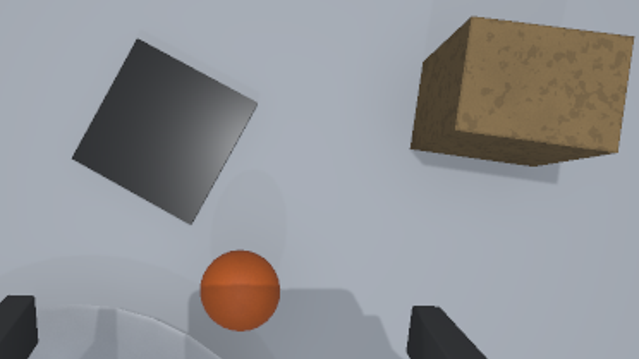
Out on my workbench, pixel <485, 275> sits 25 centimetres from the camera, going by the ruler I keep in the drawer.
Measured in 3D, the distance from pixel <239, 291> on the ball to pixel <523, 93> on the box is 12 centimetres.
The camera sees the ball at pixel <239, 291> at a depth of 21 centimetres.
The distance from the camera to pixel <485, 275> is 25 centimetres.
